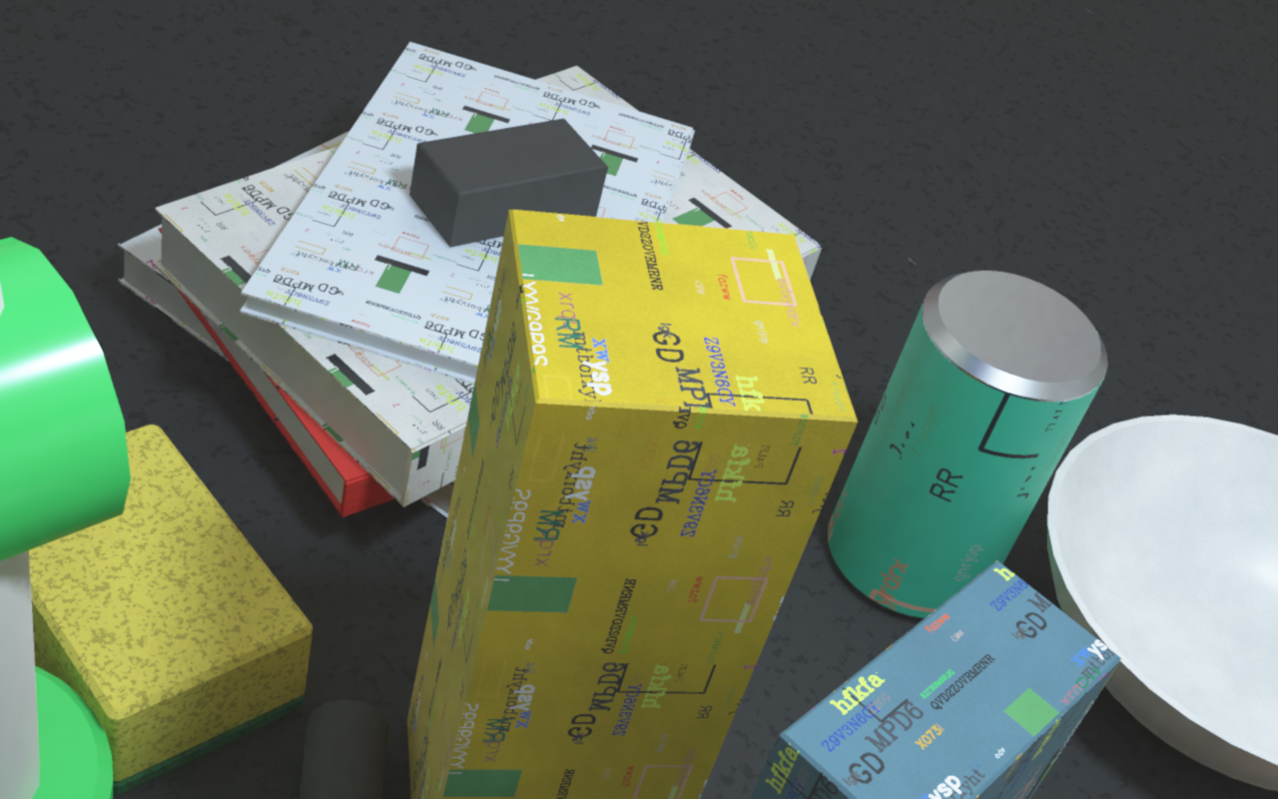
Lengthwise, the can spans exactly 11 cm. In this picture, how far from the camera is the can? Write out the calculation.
Physical size = 11.0 cm (as stated)
Endpoints: (880, 605), (1041, 284)
Apparent size = sqrt((1041 - 880)^2 + (605 - 284)^2) = 359 px
Focal length ≈ 1630 px
Distance from the camera = focal length * physical size / apparent size = 1630 * 11.0 / 359 = 49.9 cm
